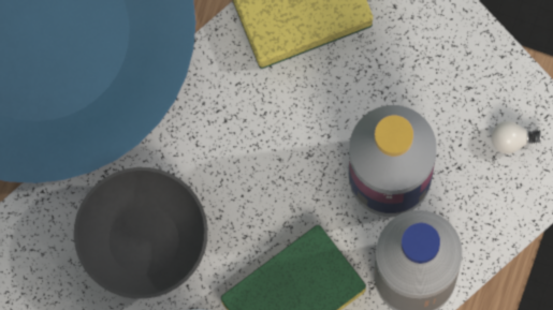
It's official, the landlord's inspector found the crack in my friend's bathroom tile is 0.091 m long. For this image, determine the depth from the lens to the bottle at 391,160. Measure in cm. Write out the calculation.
True size ≈ 6.7 cm
Edges: (349, 160), (434, 160)
Apparent size = 434 − 349 = 85 px
Focal length ≈ 2720 px
Depth = focal length × true size ÷ apparent size = 2720 × 6.7 ÷ 85 = 214.4 cm
